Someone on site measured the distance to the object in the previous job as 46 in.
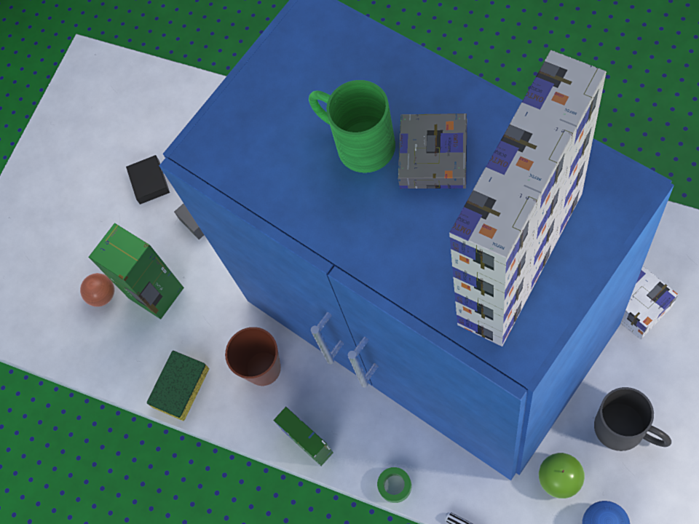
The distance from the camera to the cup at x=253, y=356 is 66 in.
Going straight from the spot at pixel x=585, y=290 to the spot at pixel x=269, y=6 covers 70 in.
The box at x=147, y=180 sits 71 in from the camera.
